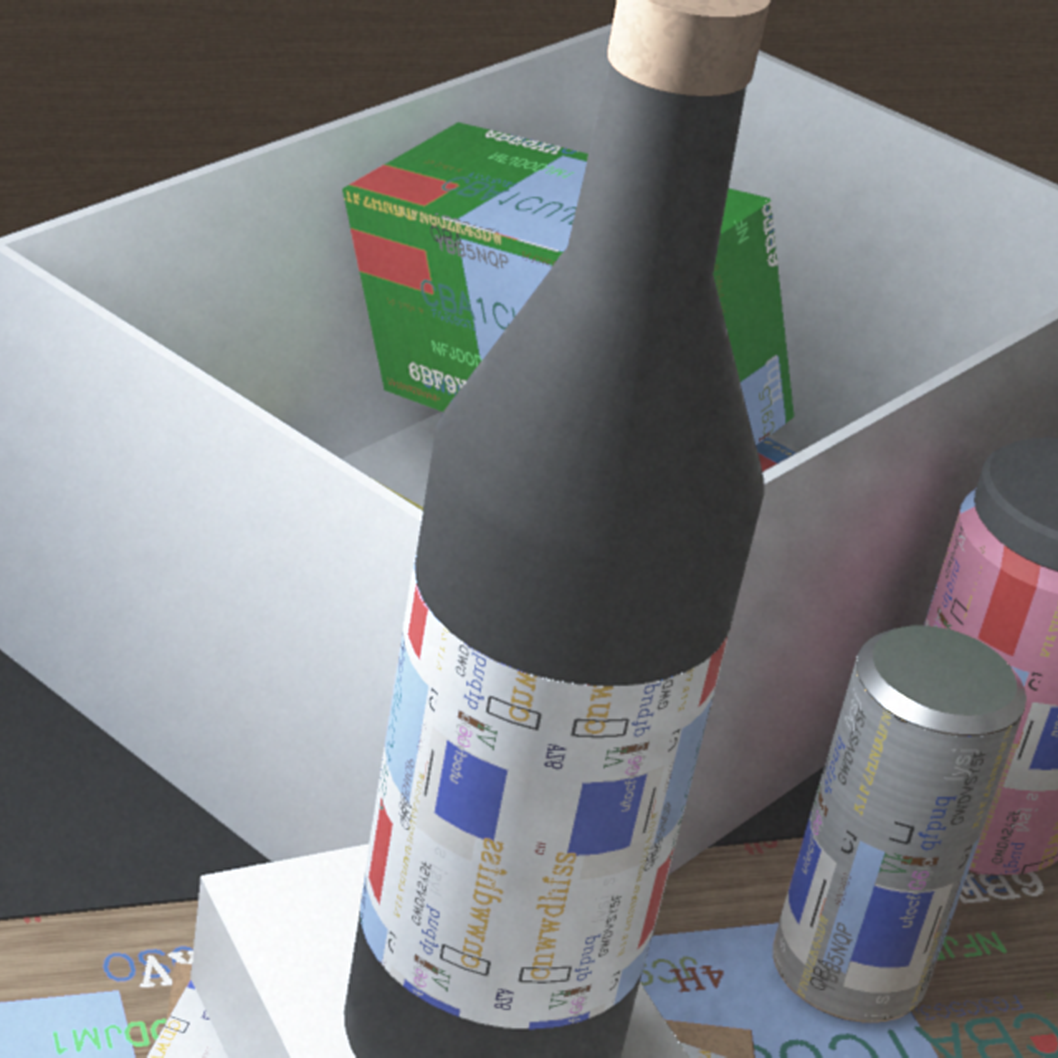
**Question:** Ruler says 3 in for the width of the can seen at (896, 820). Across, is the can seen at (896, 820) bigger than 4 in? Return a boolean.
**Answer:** False

